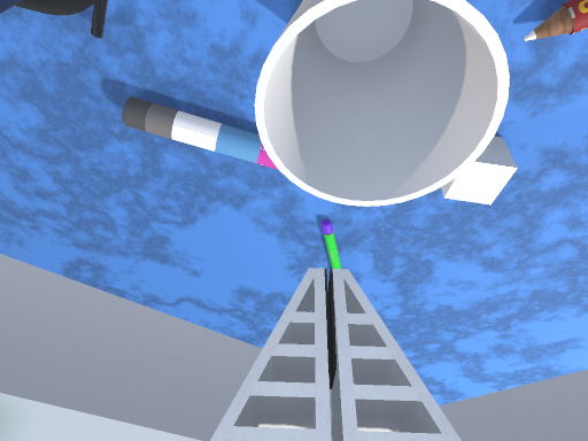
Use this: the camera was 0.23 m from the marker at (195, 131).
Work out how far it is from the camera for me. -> 0.23 m from the camera.
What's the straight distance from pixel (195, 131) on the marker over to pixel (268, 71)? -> I get 0.132 m.
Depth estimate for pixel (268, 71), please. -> Depth: 0.11 m.
